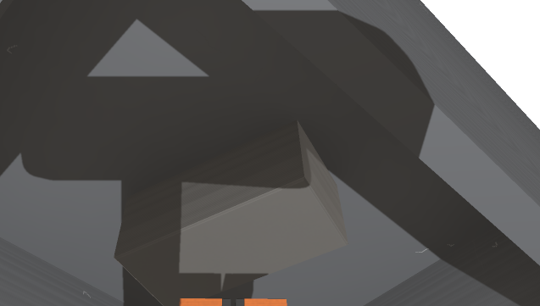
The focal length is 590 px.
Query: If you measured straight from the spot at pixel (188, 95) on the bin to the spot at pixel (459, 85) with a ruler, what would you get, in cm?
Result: approx 8 cm
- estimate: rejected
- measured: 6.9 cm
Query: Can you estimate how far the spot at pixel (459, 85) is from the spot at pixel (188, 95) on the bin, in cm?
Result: From what you told me, 6.9 cm.
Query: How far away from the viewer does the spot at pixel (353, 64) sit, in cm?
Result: That's 6.3 cm.
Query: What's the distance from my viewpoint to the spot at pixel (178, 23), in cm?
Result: Depth: 12.9 cm.
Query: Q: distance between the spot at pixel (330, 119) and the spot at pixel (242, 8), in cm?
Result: I get 3.6 cm.
